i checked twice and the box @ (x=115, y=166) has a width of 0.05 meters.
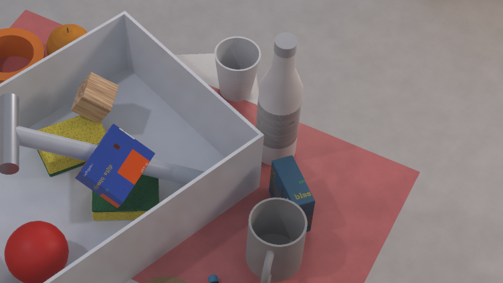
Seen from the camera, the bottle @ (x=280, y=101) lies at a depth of 1.07 meters.
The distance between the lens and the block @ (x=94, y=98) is 1.12 meters.
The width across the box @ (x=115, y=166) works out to 0.05 meters.
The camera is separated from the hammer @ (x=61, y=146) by 1.04 meters.
